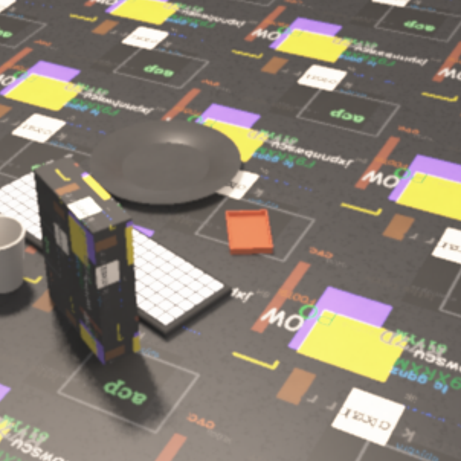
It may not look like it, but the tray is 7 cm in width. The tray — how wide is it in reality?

7 cm.

